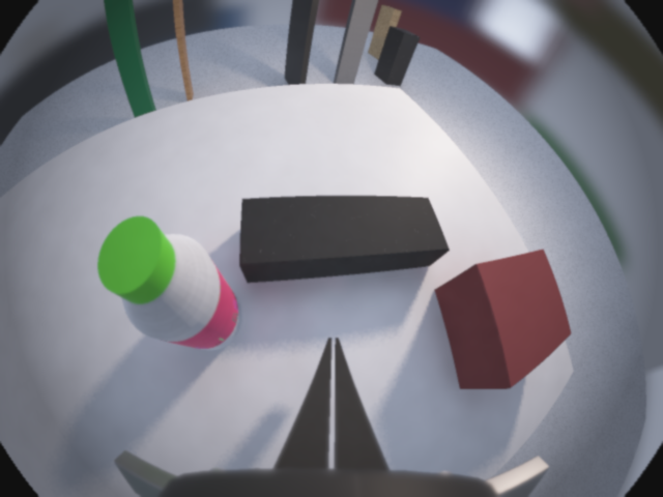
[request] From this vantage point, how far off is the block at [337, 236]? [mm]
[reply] 160 millimetres
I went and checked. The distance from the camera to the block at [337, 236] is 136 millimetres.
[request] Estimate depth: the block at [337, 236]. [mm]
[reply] 136 millimetres
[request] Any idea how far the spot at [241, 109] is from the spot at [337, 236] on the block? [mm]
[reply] 207 millimetres
